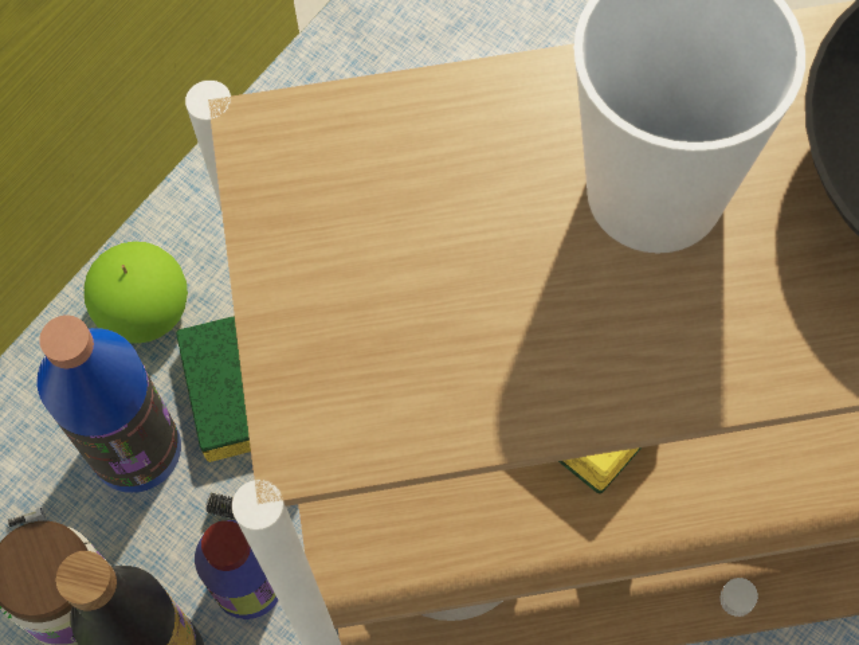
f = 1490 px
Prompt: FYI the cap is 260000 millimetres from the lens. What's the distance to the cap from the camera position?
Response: It looks closer to 1019 millimetres, so I'd double-check that 260000 millimetres.

